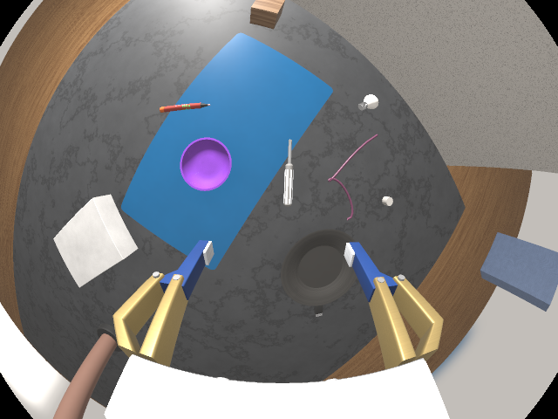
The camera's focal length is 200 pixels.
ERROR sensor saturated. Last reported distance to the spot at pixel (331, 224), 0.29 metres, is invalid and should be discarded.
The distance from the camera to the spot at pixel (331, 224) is 0.36 metres.
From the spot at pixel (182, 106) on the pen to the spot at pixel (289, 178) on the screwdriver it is 0.22 metres.
